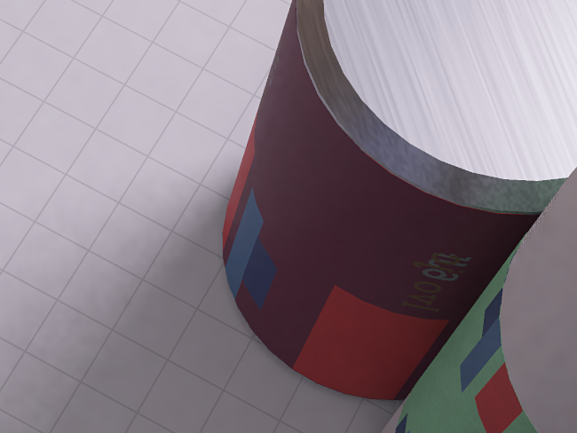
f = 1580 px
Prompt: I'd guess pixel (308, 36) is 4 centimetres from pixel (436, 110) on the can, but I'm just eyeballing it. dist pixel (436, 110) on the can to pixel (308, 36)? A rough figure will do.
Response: The direct distance between pixel (436, 110) on the can and pixel (308, 36) works out to 3 centimetres.

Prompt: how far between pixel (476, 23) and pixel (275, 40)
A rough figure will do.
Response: Measured point to point, pixel (476, 23) and pixel (275, 40) are 13 centimetres apart.

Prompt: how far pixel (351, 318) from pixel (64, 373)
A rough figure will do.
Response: Taking depth into account, pixel (351, 318) and pixel (64, 373) are 7 centimetres apart.

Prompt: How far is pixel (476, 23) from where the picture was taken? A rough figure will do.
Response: The range from the camera to pixel (476, 23) is 28 centimetres.

